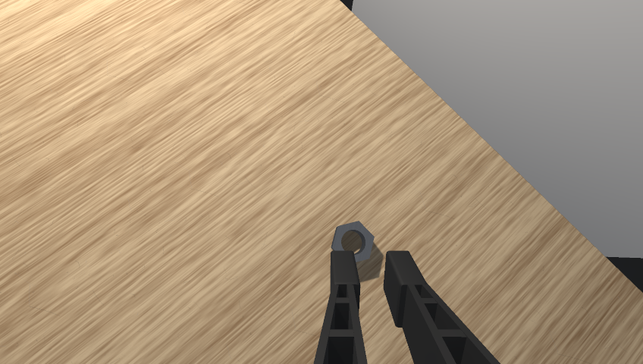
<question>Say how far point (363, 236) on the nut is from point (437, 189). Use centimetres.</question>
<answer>8.9</answer>
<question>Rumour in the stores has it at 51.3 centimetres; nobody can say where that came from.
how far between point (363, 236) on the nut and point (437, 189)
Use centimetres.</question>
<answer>8.9</answer>
